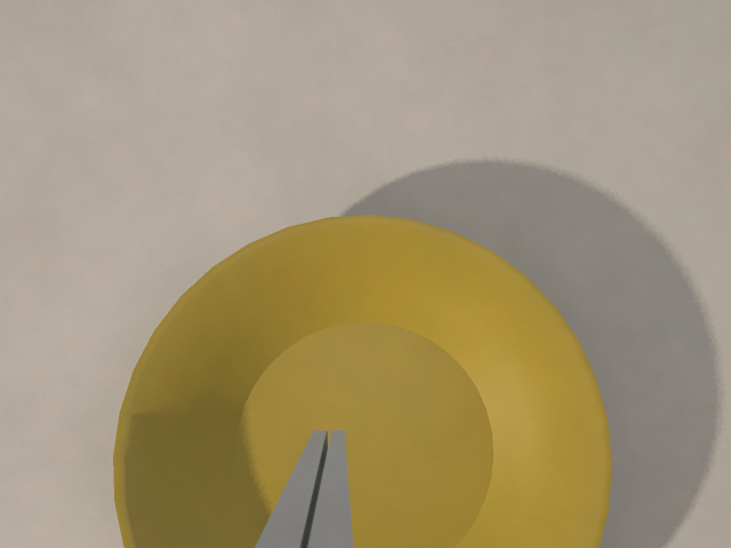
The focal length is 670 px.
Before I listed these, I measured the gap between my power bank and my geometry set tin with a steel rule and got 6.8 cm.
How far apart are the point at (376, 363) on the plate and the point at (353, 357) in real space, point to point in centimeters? 0.8 cm
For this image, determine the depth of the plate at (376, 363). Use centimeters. 22.6 cm
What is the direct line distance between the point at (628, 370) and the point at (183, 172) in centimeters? 16.9 cm
